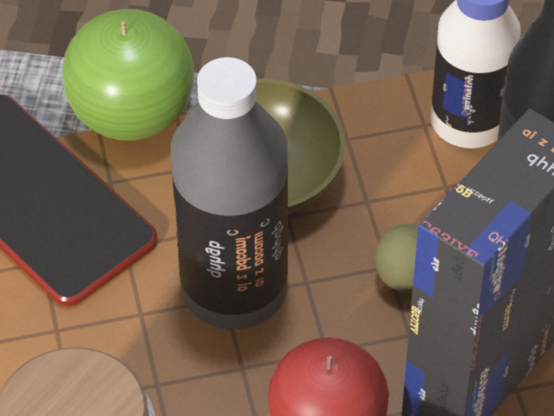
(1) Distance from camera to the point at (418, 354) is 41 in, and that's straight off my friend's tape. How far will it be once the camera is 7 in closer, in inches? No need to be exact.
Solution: 34 in
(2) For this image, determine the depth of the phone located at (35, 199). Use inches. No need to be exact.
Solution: 46 in
